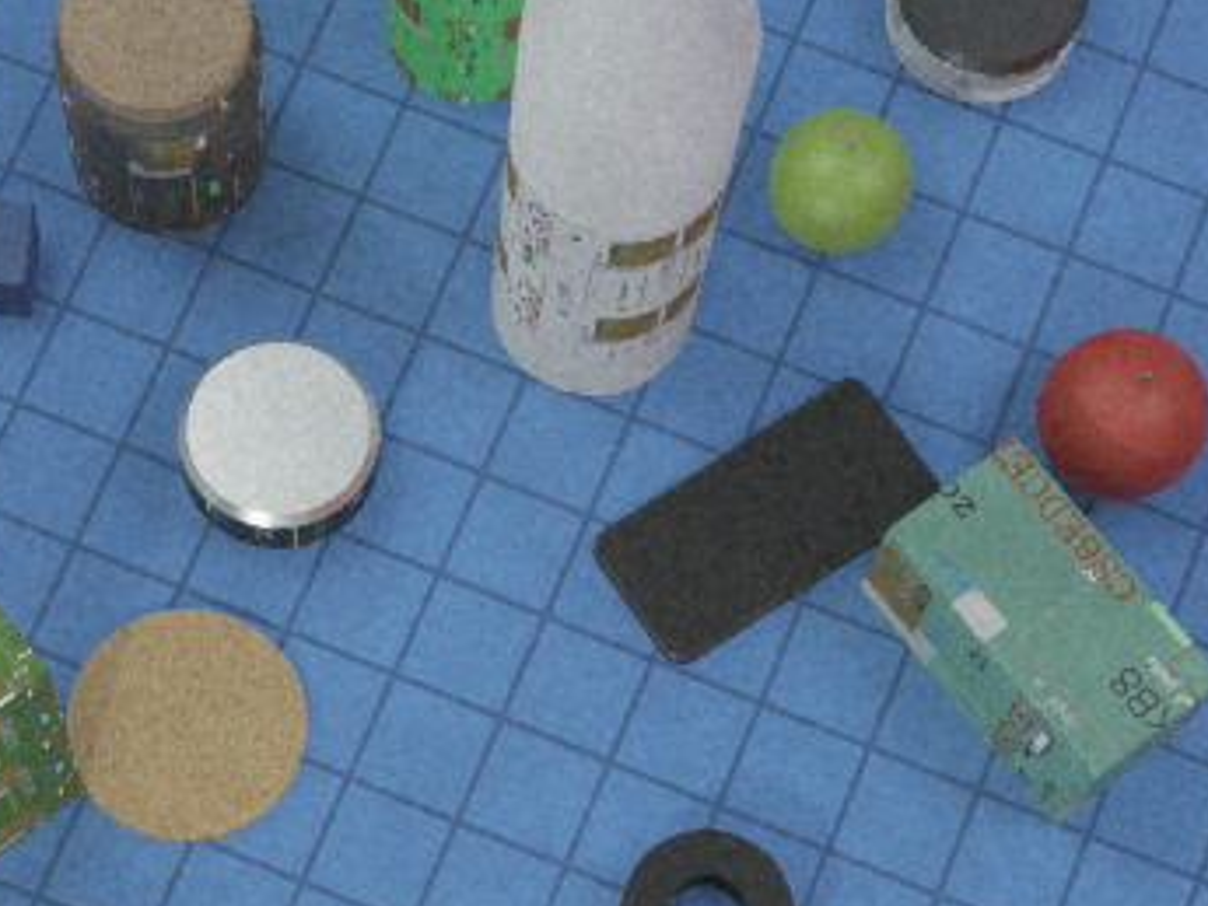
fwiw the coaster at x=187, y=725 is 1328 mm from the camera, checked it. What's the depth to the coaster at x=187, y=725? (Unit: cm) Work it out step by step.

Depth ≈ 132.8 cm (as stated)
Answer: 132.8 cm
